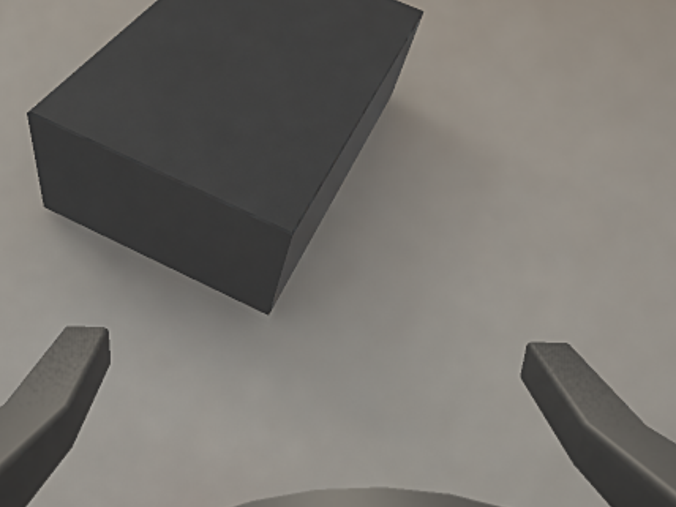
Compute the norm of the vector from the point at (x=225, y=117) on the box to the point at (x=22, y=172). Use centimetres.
about 10.1 cm
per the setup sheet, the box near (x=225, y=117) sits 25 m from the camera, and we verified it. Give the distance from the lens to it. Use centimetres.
Roughly 24.7 cm. The 25 m figure must have the wrong number or unit.
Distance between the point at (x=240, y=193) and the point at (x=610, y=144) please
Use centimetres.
about 25.2 cm
